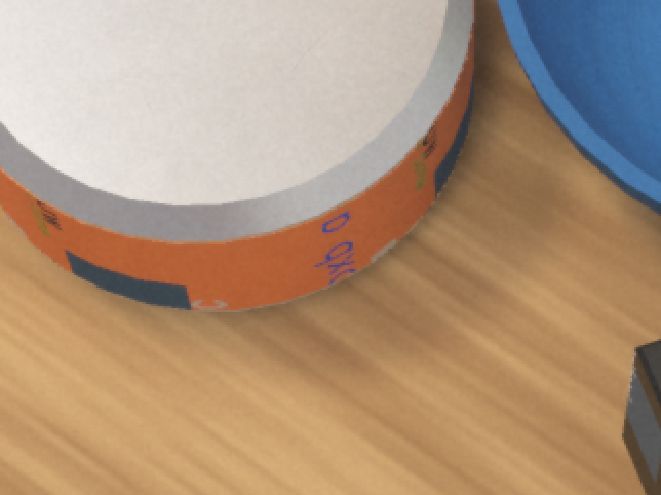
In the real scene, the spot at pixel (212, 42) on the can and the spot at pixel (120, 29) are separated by 1.5 cm, point to point.
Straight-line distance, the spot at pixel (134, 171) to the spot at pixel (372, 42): 4.2 cm.
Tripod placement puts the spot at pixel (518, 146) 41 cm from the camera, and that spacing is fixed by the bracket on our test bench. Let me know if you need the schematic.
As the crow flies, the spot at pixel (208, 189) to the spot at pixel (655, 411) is 7.5 cm.
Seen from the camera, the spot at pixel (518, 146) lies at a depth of 41 cm.
